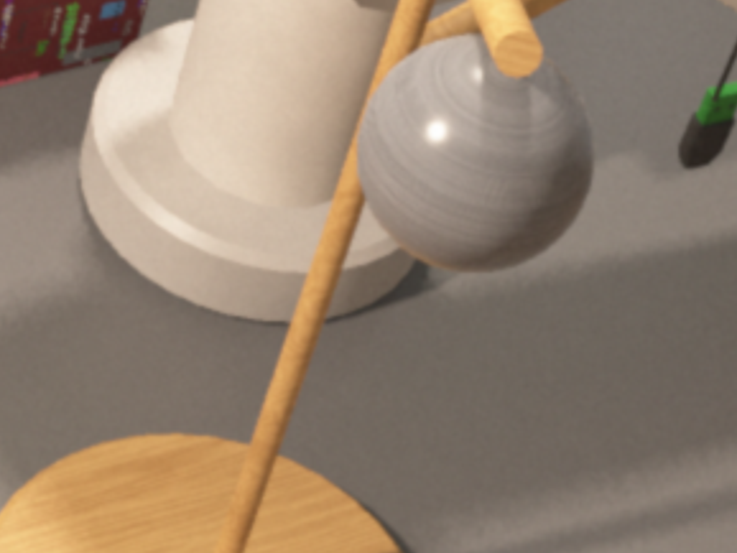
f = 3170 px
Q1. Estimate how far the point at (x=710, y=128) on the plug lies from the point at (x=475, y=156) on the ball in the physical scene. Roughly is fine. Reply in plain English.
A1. The point at (x=475, y=156) on the ball and the point at (x=710, y=128) on the plug are 11in apart.

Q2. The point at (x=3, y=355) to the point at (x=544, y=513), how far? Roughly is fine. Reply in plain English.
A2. The Euclidean distance from the point at (x=3, y=355) to the point at (x=544, y=513) measures 8in.

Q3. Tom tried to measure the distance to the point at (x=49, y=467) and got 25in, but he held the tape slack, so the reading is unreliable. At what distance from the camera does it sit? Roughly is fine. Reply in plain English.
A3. The range from the camera to the point at (x=49, y=467) is 42in.

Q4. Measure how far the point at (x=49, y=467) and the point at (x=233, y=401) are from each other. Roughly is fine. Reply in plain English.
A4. The segment joining the point at (x=49, y=467) and the point at (x=233, y=401) has a length of 3in.

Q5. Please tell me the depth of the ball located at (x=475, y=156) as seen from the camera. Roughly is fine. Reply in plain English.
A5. The distance between the lens and the ball located at (x=475, y=156) is 29in.

